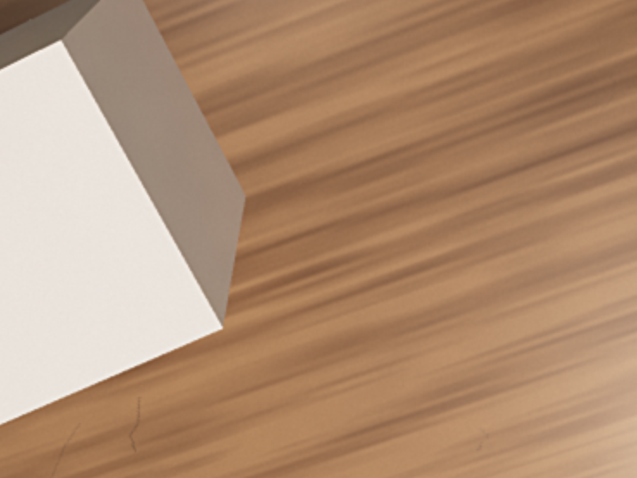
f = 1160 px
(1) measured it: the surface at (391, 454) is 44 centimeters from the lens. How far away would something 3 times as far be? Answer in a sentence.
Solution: Going by the figure you gave, it's 132 centimeters.
